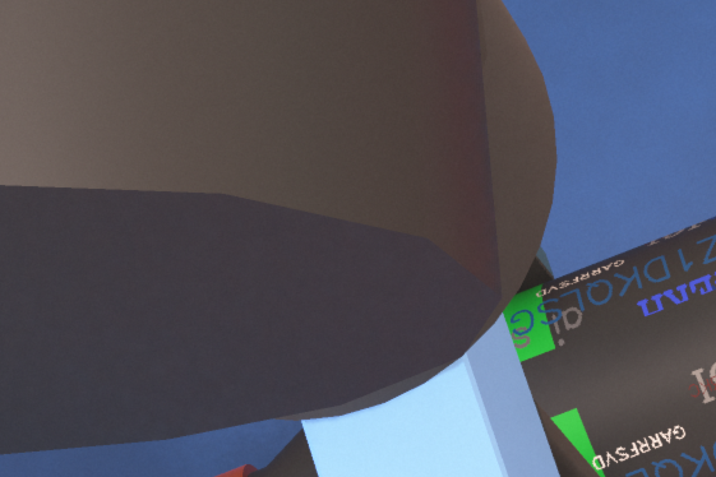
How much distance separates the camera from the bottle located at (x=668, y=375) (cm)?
Approximately 48.8 centimeters.
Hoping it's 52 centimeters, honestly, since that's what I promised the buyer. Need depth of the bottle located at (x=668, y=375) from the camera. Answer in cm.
Approximately 48.8 centimeters.
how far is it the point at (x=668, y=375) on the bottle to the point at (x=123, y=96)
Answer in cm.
Approximately 32 centimeters.
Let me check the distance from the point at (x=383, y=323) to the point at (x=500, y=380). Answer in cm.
Approximately 14.1 centimeters.
